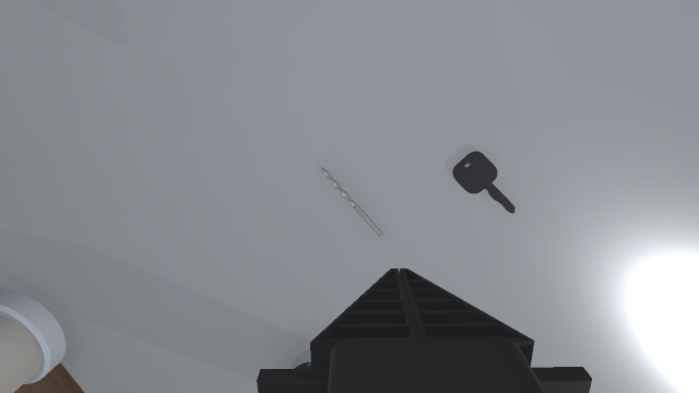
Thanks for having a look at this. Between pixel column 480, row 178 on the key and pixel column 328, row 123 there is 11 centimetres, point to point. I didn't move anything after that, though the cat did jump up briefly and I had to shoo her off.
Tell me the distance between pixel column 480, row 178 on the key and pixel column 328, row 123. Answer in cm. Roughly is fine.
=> Using the given value, 11 centimetres.
